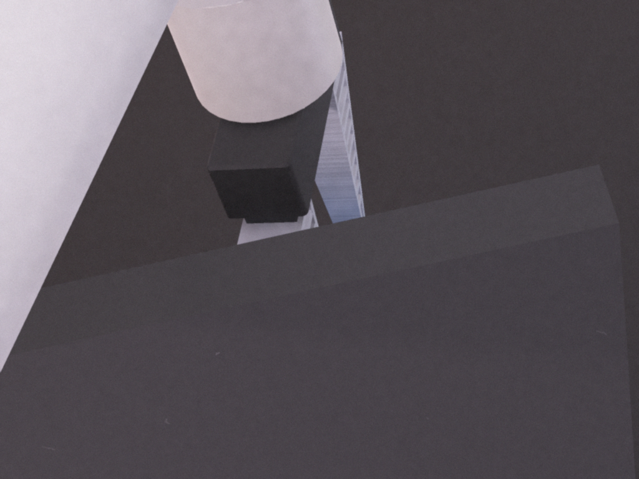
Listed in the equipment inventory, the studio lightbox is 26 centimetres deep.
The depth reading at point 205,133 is 244.5 centimetres.
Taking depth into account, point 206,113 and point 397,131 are 38.8 centimetres apart.
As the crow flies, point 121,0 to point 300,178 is 20.6 centimetres.
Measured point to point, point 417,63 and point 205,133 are 42.2 centimetres apart.
